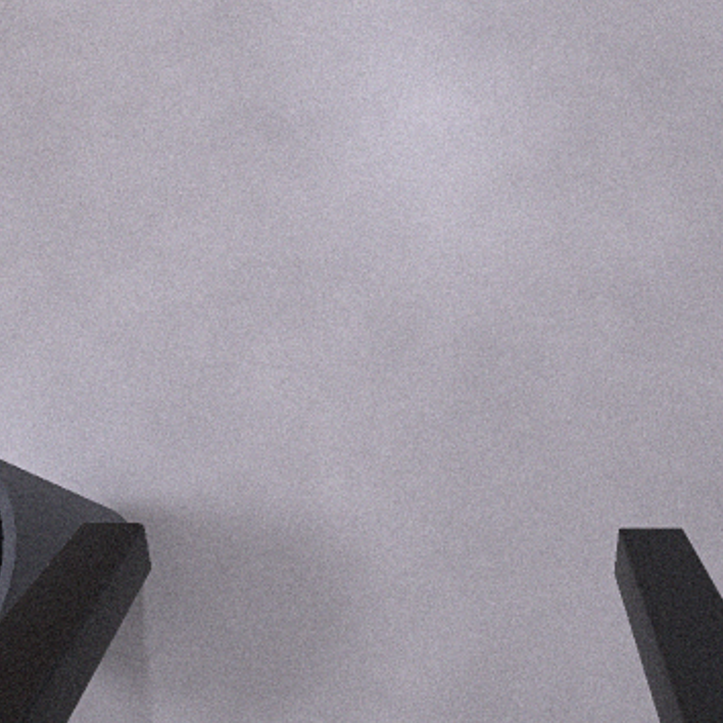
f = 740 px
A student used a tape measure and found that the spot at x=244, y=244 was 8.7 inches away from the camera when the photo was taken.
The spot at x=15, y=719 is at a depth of 2.6 inches.
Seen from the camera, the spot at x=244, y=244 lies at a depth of 8.7 inches.
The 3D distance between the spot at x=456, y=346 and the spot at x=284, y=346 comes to 1.9 inches.
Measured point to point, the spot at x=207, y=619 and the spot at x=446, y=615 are 2.3 inches apart.
